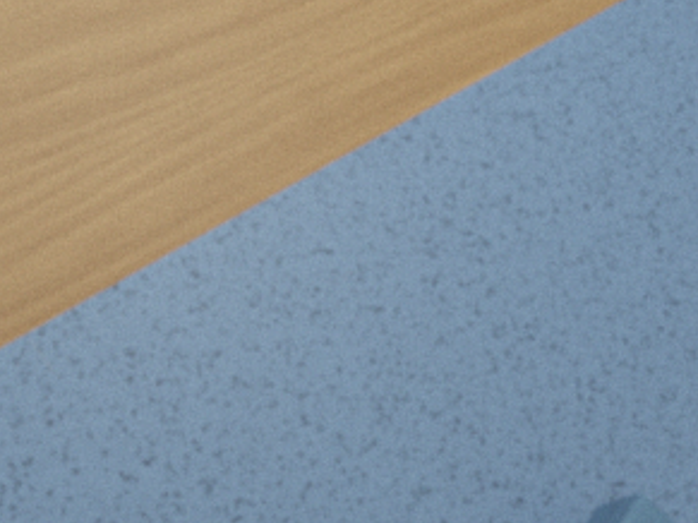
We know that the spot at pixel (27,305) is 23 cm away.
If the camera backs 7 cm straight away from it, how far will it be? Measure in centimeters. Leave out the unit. 30
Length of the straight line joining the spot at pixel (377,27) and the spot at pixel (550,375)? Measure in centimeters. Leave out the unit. 11
